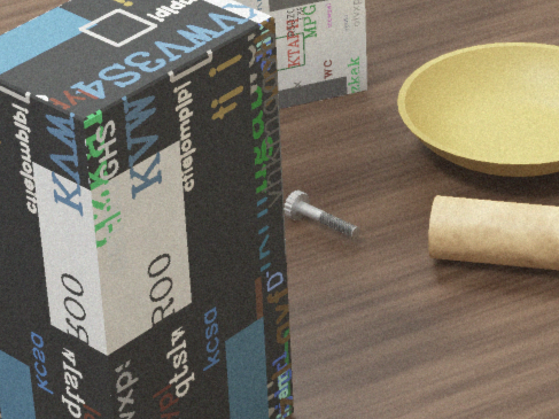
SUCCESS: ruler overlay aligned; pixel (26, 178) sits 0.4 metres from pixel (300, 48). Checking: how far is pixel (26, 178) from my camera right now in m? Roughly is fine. 1.04 metres
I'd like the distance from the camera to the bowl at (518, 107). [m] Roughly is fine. 1.41 metres
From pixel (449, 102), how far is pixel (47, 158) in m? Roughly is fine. 0.44 metres
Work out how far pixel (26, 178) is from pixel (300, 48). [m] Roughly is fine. 0.4 metres
